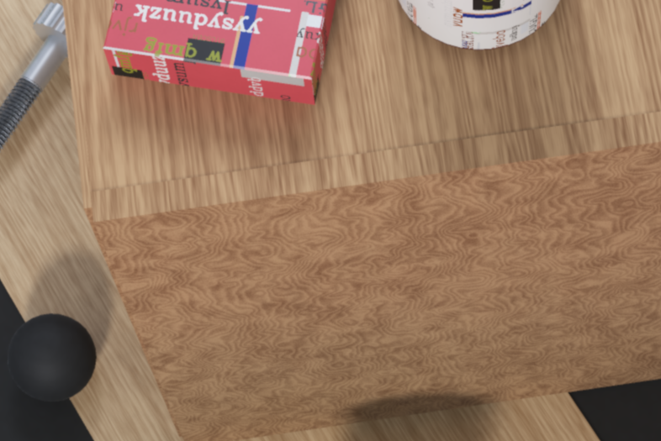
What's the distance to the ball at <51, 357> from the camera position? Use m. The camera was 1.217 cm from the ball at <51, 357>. Roughly 1.217 metres. The 1.217 cm figure must have the wrong number or unit.
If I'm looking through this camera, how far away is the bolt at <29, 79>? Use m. 1.303 metres.
